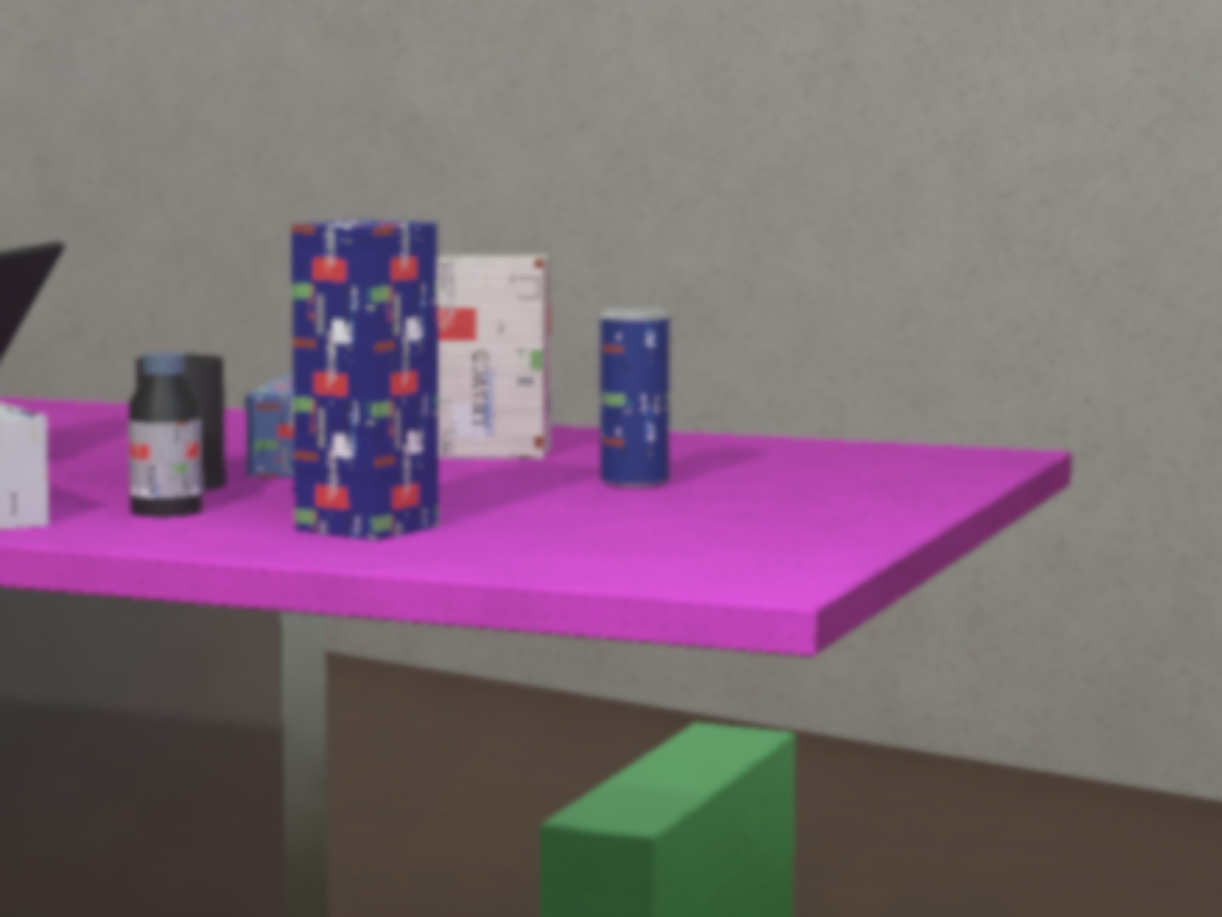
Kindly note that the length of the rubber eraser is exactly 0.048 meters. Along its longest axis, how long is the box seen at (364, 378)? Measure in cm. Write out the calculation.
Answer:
Distance from the camera ≈ 178.1 cm
Endpoints: (364, 222), (364, 538)
Apparent span = 538 − 222 = 316 px
Focal length ≈ 2660 px
Physical span = distance from the camera × apparent span / focal length = 178.1 × 316 / 2660 = 21.2 cm
